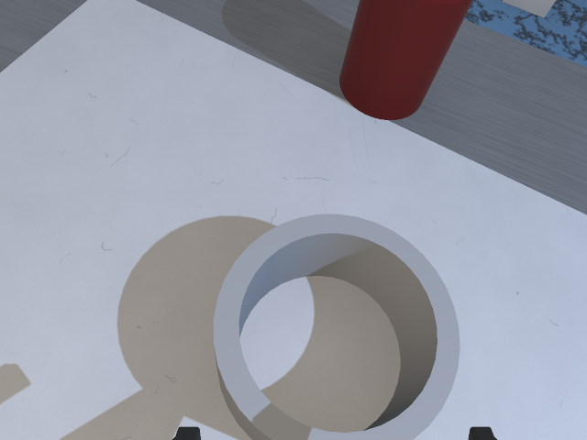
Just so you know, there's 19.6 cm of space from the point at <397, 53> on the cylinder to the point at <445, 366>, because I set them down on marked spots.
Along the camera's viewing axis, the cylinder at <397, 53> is 31.1 cm out.
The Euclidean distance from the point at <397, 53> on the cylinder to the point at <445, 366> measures 19.6 cm.
